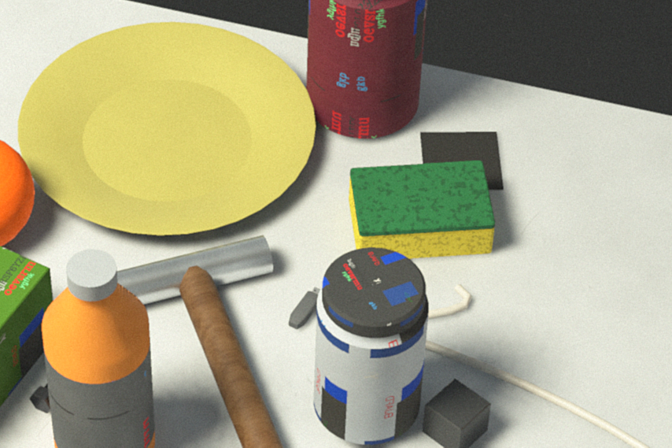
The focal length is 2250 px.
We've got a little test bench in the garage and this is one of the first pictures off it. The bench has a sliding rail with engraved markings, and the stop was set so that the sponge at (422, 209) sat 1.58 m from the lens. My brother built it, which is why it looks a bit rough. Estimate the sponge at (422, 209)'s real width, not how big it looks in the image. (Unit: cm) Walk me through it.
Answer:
Depth ≈ 158.0 cm, as given
Opposite edges: (419, 163), (424, 257)
Apparent span = √((424 − 419)² + (257 − 163)²) = 94 px
True span = depth × apparent span ÷ focal length = 158.0 × 94 ÷ 2250 = 6.6 cm
